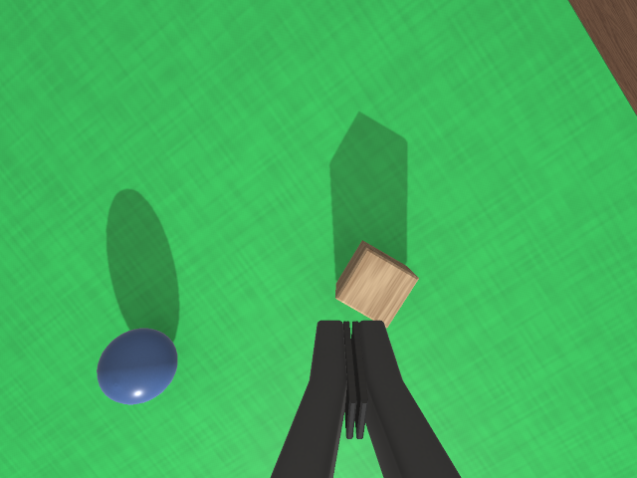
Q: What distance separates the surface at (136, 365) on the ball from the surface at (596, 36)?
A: 1439 millimeters
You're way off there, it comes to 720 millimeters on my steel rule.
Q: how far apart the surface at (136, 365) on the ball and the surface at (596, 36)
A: 720 millimeters
